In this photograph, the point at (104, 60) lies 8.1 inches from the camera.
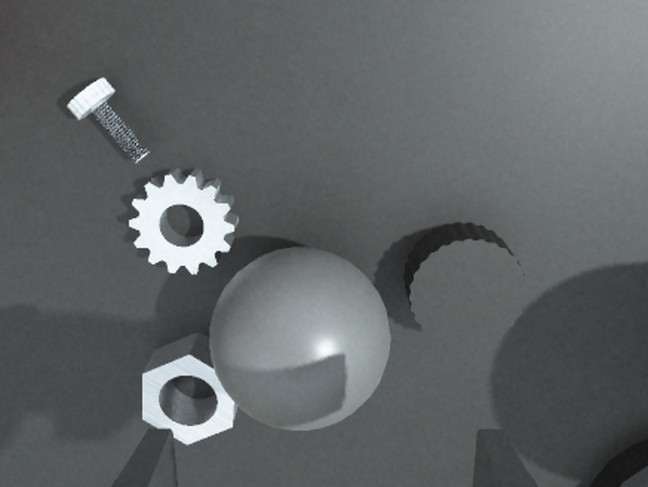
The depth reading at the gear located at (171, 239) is 8.6 inches.
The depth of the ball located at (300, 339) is 7 inches.
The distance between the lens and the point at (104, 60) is 8.1 inches.
